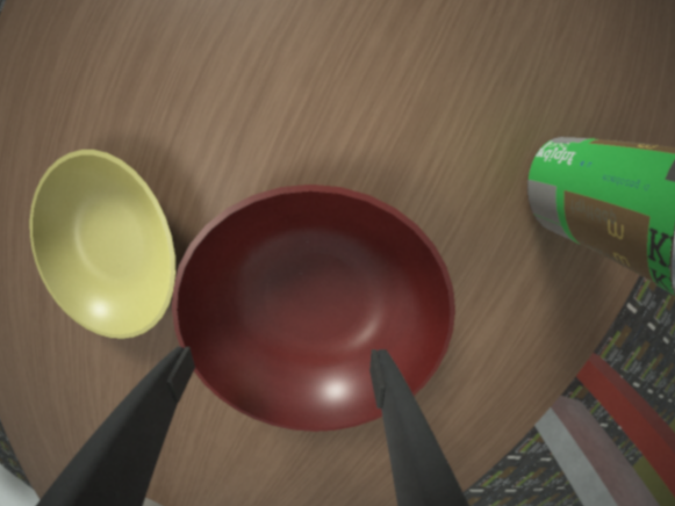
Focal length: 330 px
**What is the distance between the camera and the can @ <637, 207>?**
3.7 inches from the camera.

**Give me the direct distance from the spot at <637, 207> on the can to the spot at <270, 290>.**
My estimate is 8 inches.

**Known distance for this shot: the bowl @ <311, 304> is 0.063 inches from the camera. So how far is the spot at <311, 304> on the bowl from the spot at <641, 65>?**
It's about 13.3 inches.

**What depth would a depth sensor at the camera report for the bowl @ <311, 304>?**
It looks closer to 8 inches, so I'd double-check that 0.063 inches.

